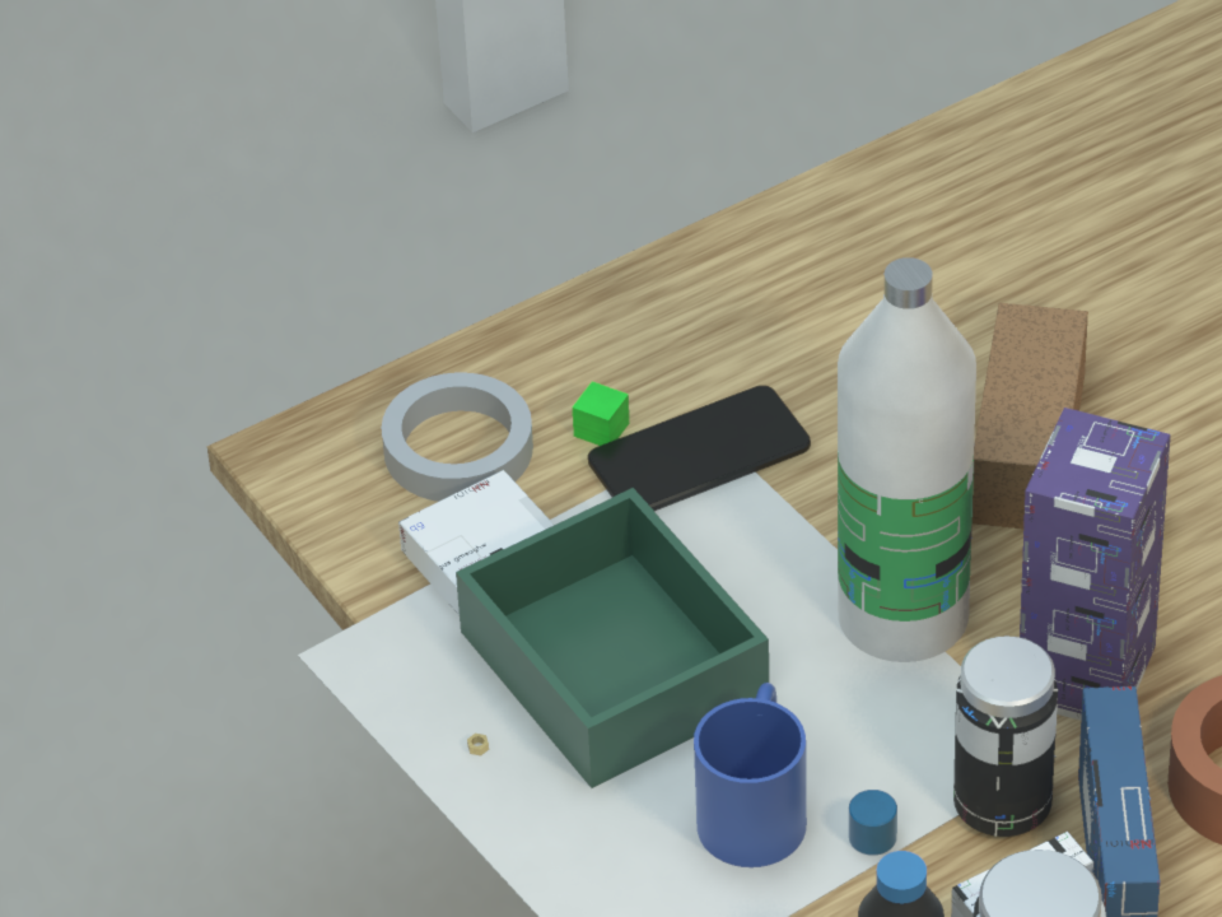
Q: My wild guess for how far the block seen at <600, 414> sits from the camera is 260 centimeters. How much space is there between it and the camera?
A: 318 centimeters.
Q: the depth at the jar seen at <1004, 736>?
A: 287 centimeters.
